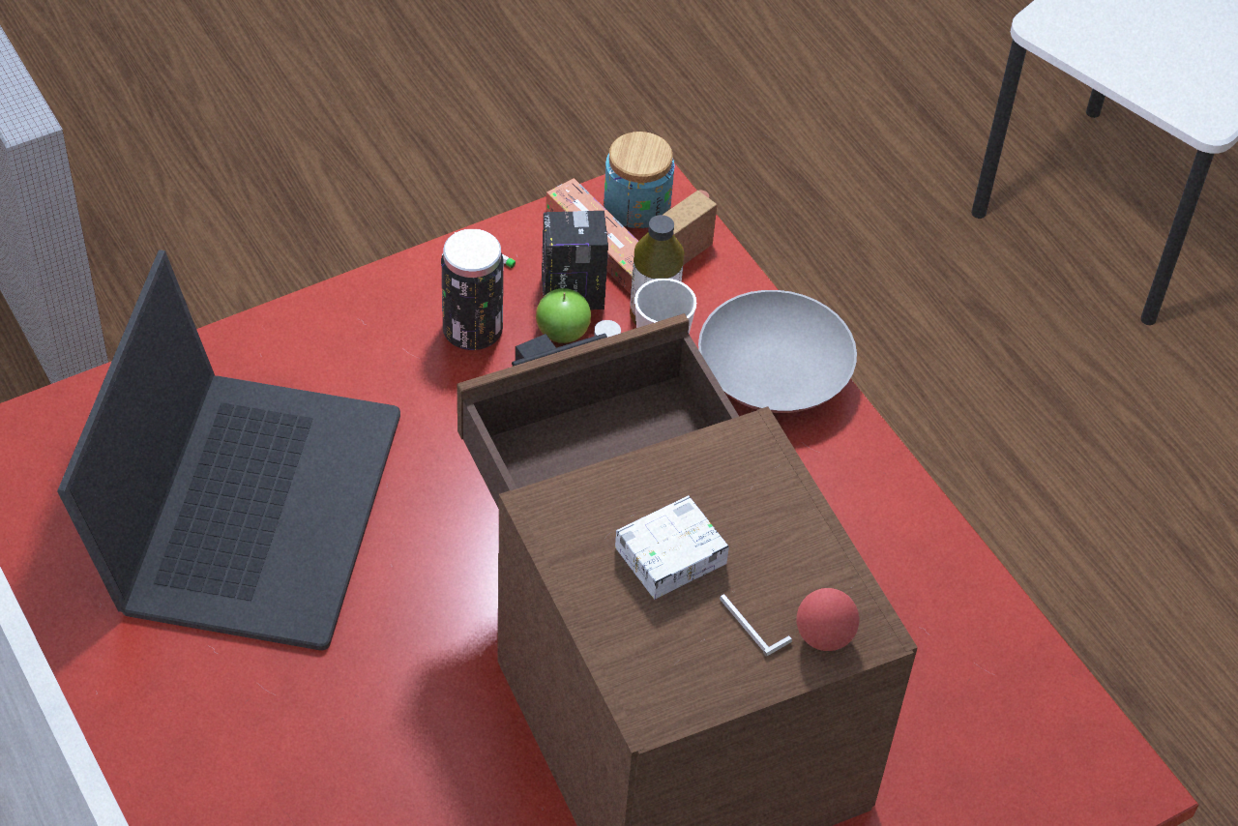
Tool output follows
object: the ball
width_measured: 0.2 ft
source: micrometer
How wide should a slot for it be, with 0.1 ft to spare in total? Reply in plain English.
That comes to 0.3 ft.
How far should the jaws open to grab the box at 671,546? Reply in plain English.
In reality, the box at 671,546 is 0.3 ft wide.
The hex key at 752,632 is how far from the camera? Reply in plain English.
In camera coordinates, the hex key at 752,632 has a depth of 7.5 ft.
